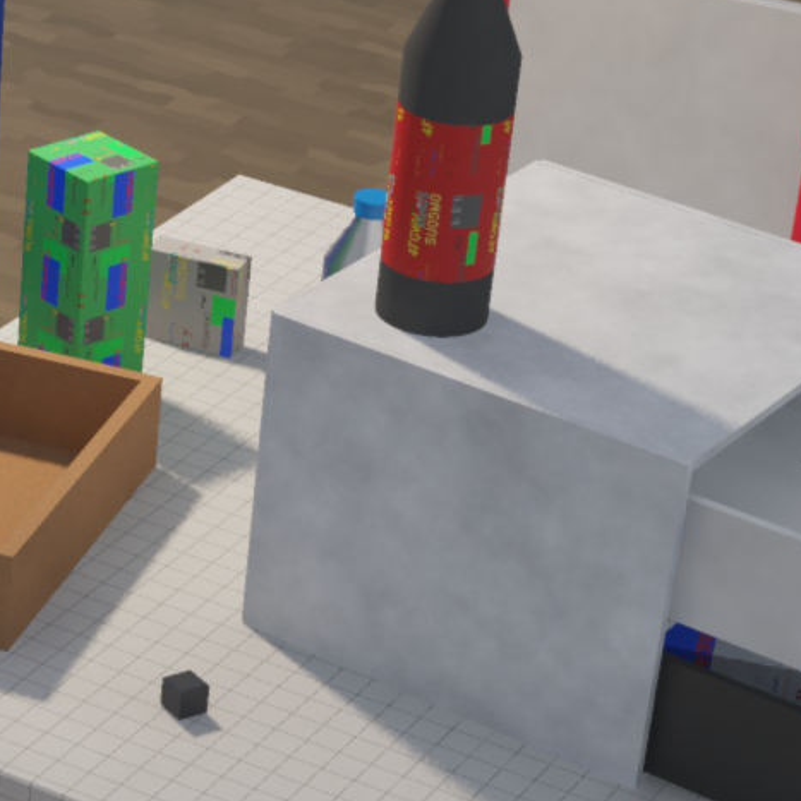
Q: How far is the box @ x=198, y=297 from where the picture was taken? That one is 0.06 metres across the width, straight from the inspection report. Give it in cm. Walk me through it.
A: Real size ≈ 6.0 cm (given)
Endpoints: (150, 286), (245, 308)
Size in pixels = √((245 - 150)² + (308 - 286)²) = 98 px
Focal length ≈ 3540 px
Depth = focal length × real size / size in pixels = 3540 × 6.0 / 98 = 216.7 cm
